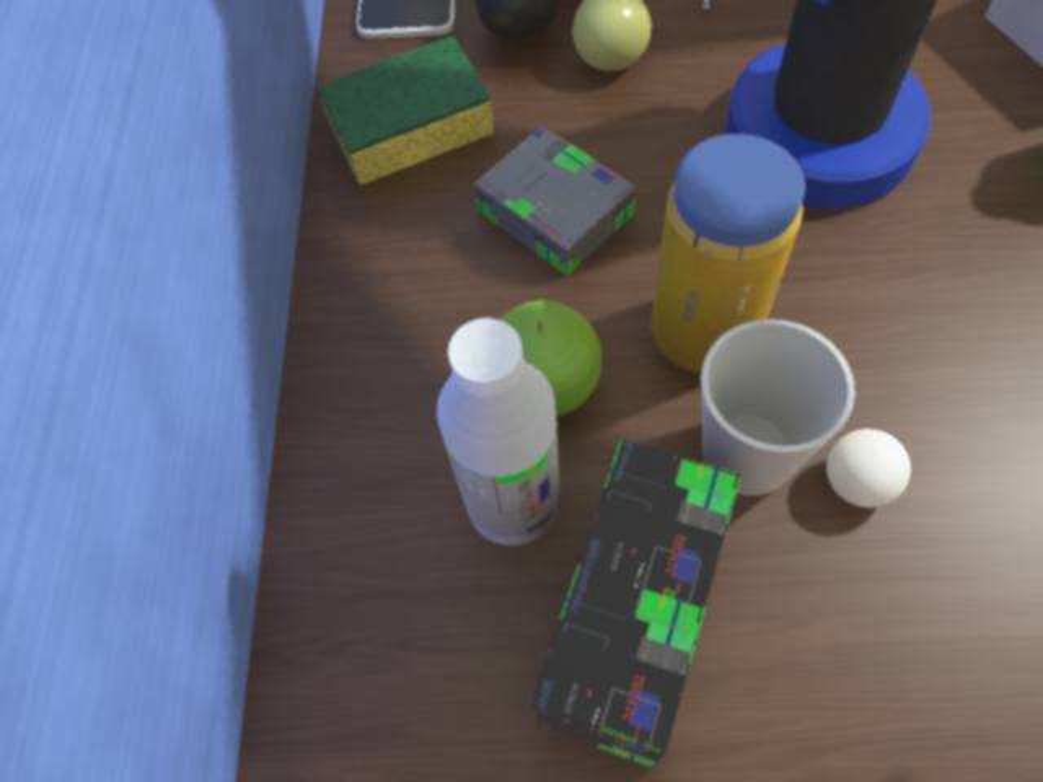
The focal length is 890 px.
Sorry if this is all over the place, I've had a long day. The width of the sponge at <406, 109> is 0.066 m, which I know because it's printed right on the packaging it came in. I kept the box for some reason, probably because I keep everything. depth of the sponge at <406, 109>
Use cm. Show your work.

Actual size ≈ 6.6 cm (from the question)
Edge pixels: (390, 59), (428, 157)
Size in the image = sqrt((428 - 390)^2 + (157 - 59)^2) = 105 px
Depth = focal length * actual size / size in the image = 890 * 6.6 / 105 = 55.9 cm
